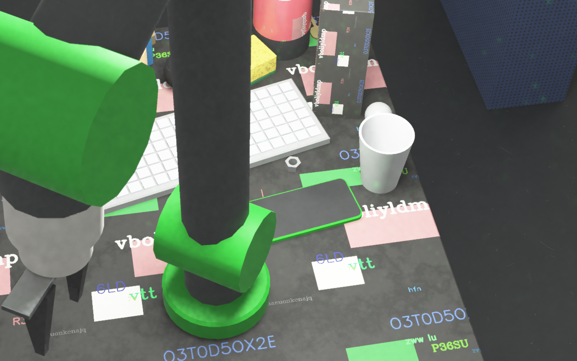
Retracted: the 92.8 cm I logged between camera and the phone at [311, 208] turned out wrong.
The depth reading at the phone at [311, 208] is 144.7 cm.
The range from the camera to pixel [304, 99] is 157 cm.
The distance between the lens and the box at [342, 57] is 147.7 cm.
